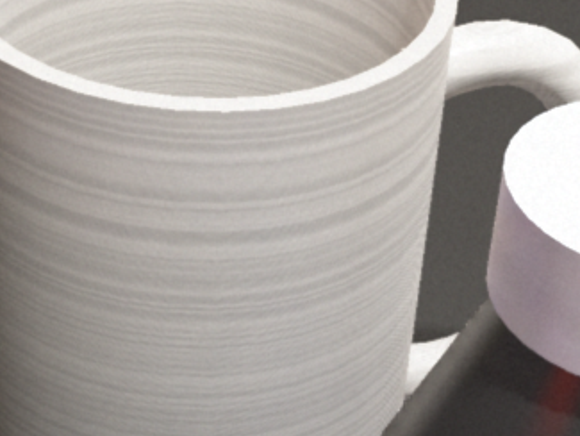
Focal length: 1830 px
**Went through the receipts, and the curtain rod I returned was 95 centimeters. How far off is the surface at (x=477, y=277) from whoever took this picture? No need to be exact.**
38 centimeters.

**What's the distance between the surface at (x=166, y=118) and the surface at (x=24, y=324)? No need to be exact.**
About 5 centimeters, straight-line.

